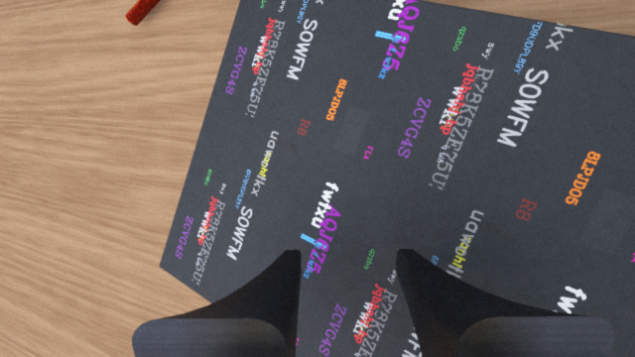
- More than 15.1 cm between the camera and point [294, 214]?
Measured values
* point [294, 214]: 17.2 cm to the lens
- yes
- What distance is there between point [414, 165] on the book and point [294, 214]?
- 6.6 cm
